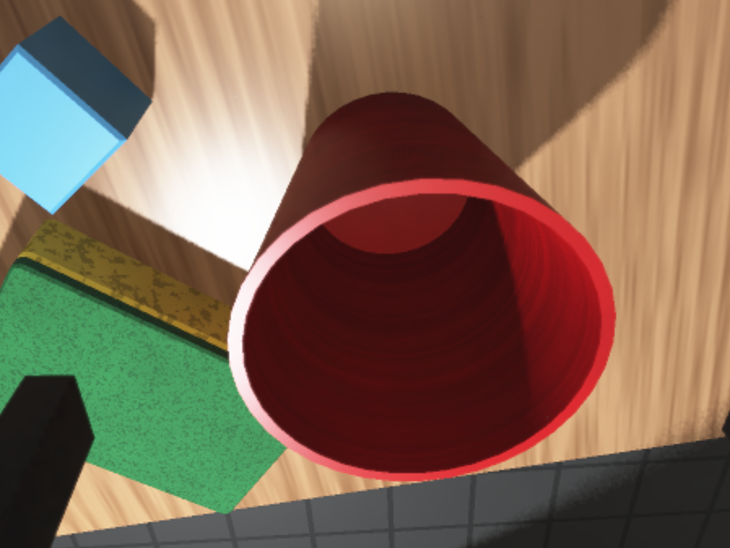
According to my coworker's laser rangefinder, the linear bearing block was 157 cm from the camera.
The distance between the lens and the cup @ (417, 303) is 21 cm.
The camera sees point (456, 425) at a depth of 18 cm.
